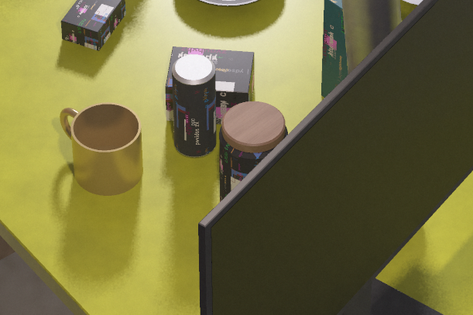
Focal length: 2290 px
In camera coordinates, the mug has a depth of 2.86 m.
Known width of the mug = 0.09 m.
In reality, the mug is 0.09 m wide.
